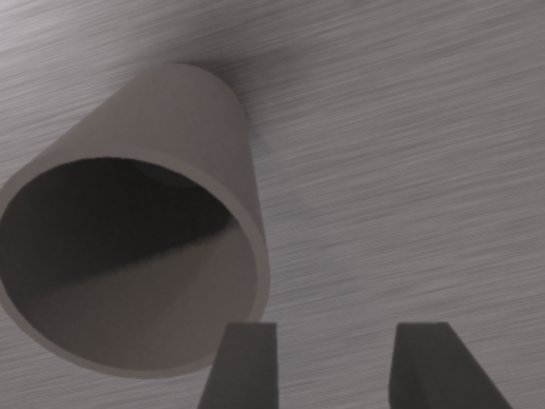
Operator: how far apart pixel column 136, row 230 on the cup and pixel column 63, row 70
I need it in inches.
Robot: Roughly 2.3 inches
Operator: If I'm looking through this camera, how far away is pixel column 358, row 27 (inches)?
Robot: Roughly 7.8 inches
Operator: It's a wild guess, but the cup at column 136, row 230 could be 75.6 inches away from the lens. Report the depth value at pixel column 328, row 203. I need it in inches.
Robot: Roughly 9 inches
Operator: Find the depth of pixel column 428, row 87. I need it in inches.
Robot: Roughly 8.2 inches
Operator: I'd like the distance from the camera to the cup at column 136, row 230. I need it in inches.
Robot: Roughly 7.8 inches
